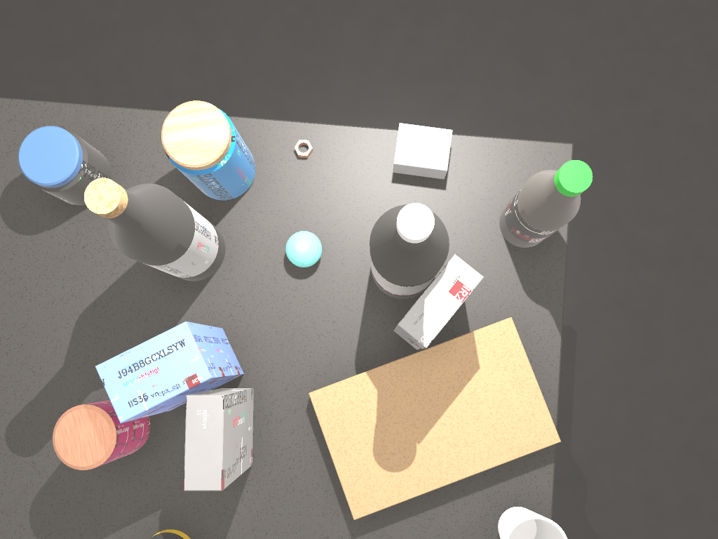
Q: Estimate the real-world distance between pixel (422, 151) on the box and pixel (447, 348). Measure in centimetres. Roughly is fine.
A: ~23 cm.
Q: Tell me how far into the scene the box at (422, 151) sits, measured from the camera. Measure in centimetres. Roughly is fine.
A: ~86 cm.
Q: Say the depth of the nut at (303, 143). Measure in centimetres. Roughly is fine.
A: ~90 cm.
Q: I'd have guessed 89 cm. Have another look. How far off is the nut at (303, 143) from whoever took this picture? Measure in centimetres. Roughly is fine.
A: ~90 cm.
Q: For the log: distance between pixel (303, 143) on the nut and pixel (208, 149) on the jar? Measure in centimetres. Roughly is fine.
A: ~17 cm.
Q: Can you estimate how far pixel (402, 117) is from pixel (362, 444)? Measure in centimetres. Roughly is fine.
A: ~109 cm.
